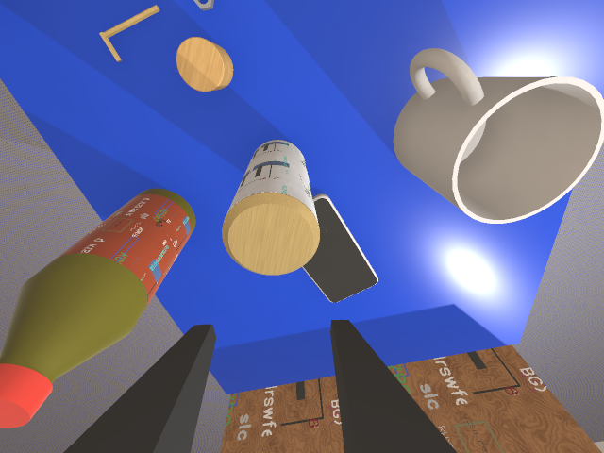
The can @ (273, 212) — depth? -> about 12.7 centimetres
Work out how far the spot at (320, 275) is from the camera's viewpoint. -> about 31.3 centimetres
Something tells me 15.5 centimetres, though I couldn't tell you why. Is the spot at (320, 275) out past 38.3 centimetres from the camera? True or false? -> false
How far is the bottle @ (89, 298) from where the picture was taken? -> about 14.5 centimetres
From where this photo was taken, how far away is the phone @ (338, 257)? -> about 30.1 centimetres
